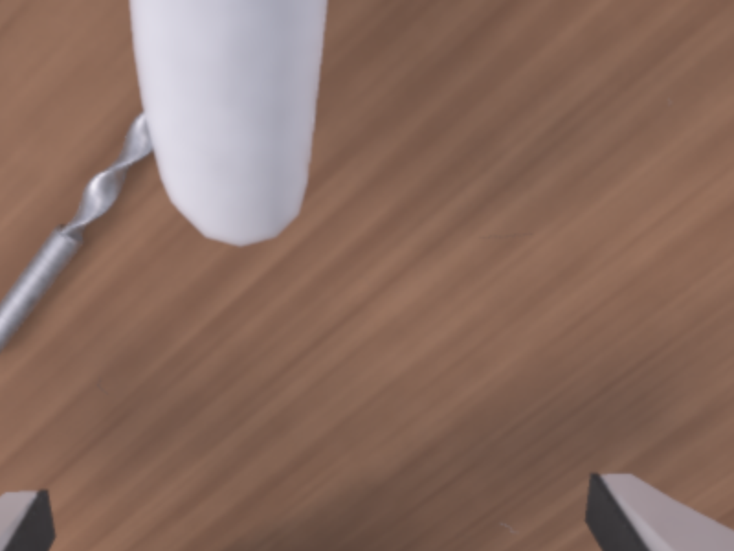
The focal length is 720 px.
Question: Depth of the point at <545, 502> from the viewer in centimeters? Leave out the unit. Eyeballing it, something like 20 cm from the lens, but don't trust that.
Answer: 13.5

